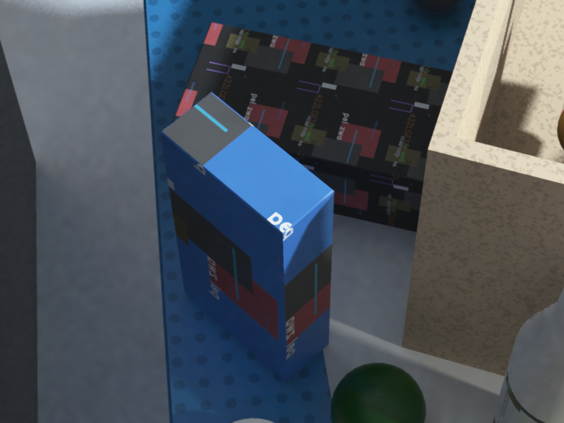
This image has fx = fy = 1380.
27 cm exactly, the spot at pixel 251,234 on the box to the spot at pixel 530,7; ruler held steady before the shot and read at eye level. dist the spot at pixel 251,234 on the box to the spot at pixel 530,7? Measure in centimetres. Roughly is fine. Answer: 27 cm
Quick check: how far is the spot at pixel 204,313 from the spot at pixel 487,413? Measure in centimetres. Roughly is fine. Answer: 14 cm
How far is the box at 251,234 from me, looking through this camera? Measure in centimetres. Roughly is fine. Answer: 53 cm
